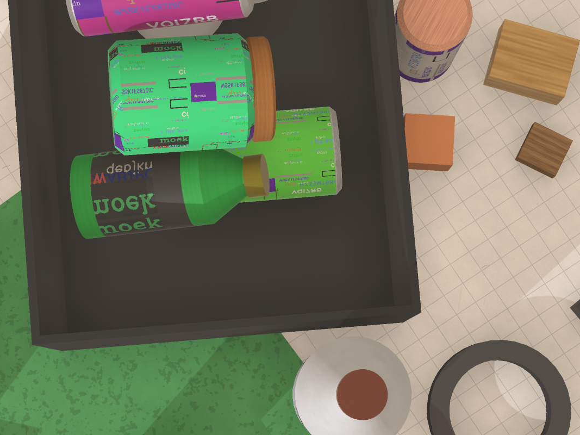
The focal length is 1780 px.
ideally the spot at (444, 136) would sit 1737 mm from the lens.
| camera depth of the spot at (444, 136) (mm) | 1335 |
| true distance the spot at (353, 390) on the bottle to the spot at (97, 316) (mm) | 353 |
